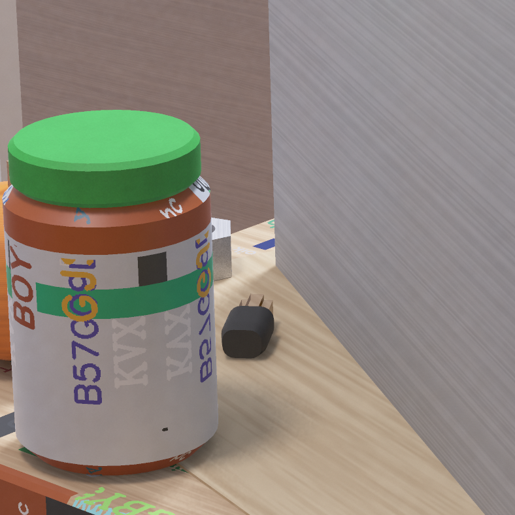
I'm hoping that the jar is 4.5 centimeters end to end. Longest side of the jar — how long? 12.2 centimeters
